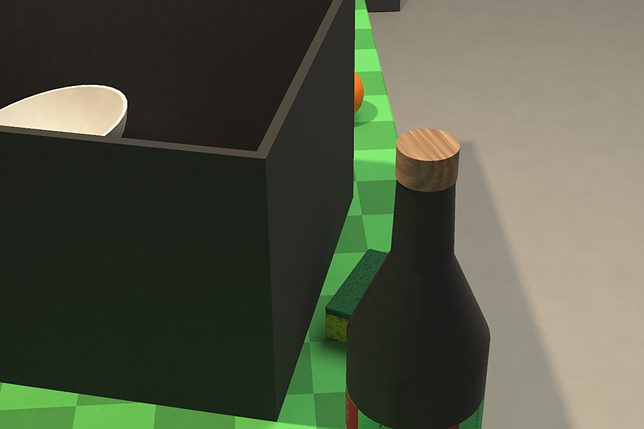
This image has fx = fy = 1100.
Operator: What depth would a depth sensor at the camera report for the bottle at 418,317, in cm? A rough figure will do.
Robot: Approx. 54 centimetres
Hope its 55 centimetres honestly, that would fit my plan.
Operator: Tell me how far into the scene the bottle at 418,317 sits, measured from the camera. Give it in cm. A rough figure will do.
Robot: Approx. 54 centimetres
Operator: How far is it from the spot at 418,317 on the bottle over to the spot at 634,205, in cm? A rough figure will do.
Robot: Approx. 181 centimetres
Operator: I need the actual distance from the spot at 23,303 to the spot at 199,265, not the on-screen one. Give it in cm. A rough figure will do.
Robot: Approx. 14 centimetres
